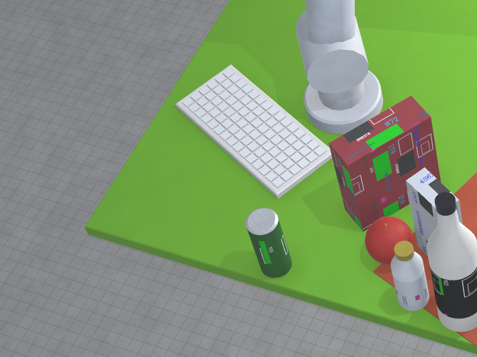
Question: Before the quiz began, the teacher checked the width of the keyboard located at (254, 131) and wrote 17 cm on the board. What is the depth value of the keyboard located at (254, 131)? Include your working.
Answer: Actual size = 17.0 cm (from the question)
Endpoints: (230, 156), (277, 104)
Apparent size = sqrt((277 - 230)^2 + (156 - 104)^2) = 70 px
Focal length ≈ 1450 px
Distance from the camera = focal length * actual size / apparent size = 1450 * 17.0 / 70 = 352.1 cm
